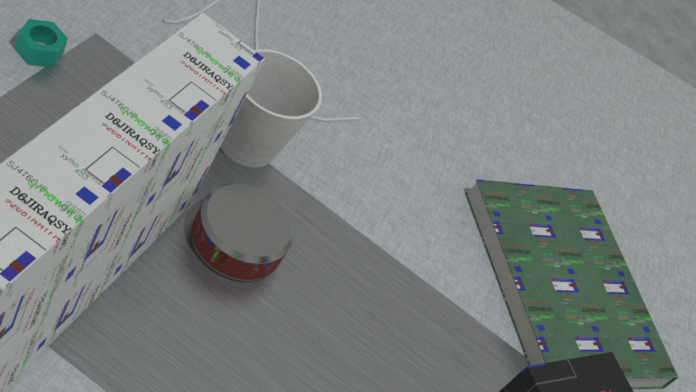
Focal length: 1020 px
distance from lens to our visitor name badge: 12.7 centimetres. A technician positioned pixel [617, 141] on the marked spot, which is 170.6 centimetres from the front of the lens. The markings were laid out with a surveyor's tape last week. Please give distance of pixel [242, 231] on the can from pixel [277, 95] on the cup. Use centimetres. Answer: It comes to 23 centimetres.
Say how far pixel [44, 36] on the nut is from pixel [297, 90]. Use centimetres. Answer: It comes to 32.5 centimetres.
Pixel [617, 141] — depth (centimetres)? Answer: No need to estimate: it's 170.6 centimetres.
